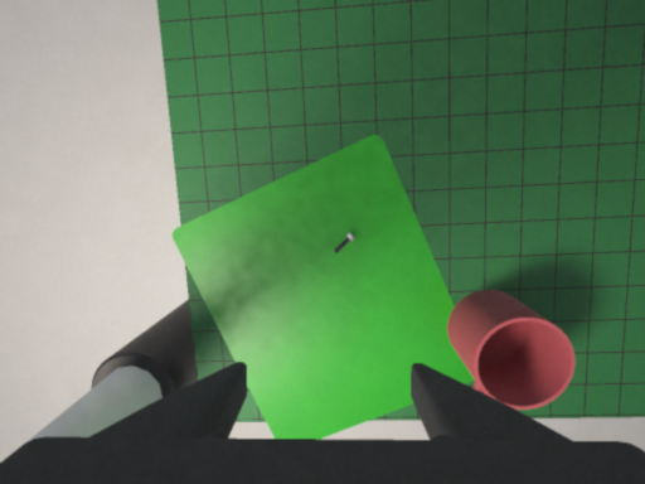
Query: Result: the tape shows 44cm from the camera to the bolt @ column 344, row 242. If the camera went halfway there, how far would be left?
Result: It works out to 22cm.
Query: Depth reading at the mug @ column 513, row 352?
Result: Along the camera's viewing axis, the mug @ column 513, row 352 is 45cm out.
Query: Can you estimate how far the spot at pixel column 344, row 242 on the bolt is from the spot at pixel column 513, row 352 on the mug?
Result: Measured in 3D, the distance from the spot at pixel column 513, row 352 on the mug to the spot at pixel column 344, row 242 on the bolt is 24cm.
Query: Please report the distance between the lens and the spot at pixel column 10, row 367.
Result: The range from the camera to the spot at pixel column 10, row 367 is 132cm.
